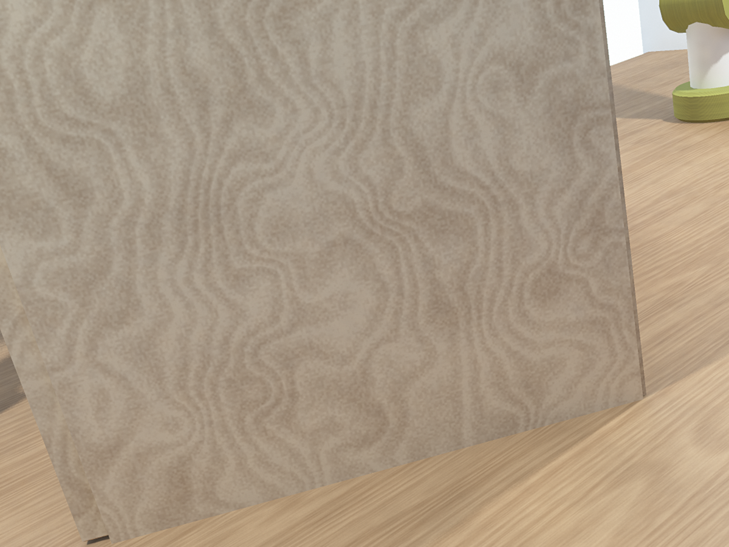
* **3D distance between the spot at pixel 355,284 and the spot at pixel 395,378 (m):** 0.054
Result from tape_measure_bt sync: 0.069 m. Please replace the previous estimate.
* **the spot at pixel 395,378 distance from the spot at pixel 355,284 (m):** 0.069
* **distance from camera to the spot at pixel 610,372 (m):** 0.556
